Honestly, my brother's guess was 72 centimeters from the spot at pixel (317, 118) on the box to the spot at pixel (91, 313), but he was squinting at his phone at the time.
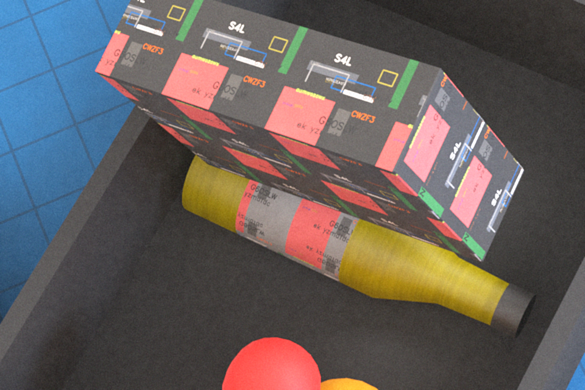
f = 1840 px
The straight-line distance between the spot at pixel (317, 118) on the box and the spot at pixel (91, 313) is 27 centimeters.
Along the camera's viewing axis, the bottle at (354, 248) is 114.8 centimeters out.
